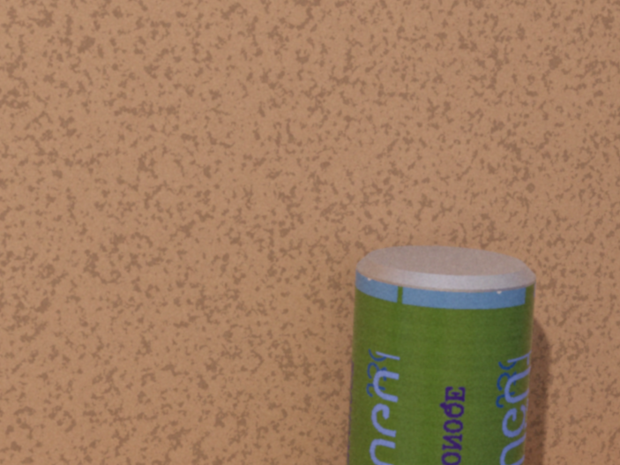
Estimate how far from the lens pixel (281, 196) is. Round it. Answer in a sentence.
The distance from the camera to pixel (281, 196) is 22 inches.
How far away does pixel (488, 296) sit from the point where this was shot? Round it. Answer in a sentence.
The distance between the lens and pixel (488, 296) is 21 inches.
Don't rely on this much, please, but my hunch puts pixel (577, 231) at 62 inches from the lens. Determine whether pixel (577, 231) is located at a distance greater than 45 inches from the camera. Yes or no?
no
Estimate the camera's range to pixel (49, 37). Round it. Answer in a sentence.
The z-distance from the camera to pixel (49, 37) is 20 inches.
